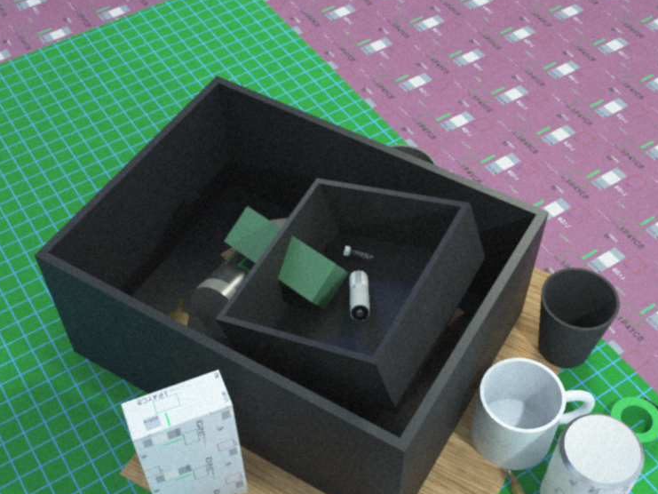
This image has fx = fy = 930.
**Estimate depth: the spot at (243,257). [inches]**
37.9 in.

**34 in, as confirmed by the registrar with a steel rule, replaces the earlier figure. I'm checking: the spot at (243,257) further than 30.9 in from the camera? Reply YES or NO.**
YES.

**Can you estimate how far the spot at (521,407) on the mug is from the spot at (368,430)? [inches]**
9.2 in.

